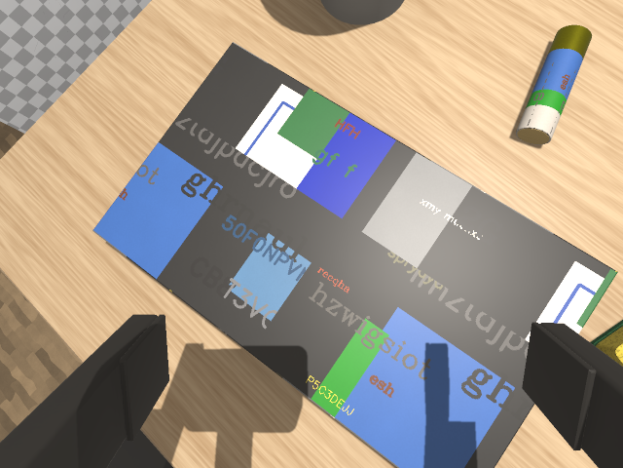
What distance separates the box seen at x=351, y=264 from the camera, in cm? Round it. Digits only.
21
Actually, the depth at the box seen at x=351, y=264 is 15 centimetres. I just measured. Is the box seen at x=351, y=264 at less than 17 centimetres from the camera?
Yep.
